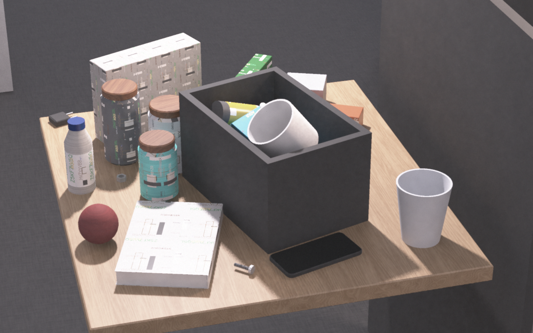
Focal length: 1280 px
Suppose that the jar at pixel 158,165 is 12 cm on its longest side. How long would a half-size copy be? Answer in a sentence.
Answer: Going by the figure you gave, it's 6 cm.
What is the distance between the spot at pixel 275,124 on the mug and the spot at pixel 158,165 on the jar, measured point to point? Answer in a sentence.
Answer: It comes to 21 cm.
